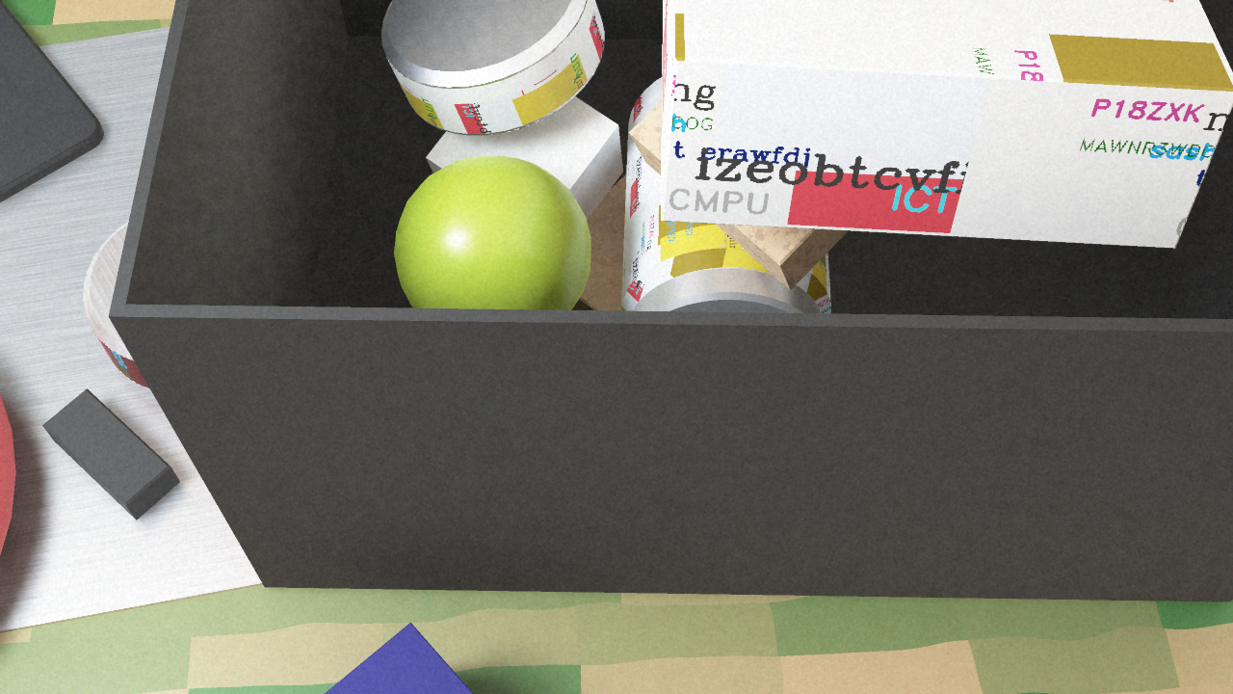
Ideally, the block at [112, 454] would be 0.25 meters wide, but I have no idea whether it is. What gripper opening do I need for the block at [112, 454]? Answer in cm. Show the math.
Distance ≈ 63.6 cm
Edges: (89, 475), (132, 431)
Apparent span = √((132 - 89)² + (475 - 431)²) = 62 px
Focal length ≈ 1500 px
Actual span = distance · apparent span / focal length = 63.6 · 62 / 1500 = 2.6 cm
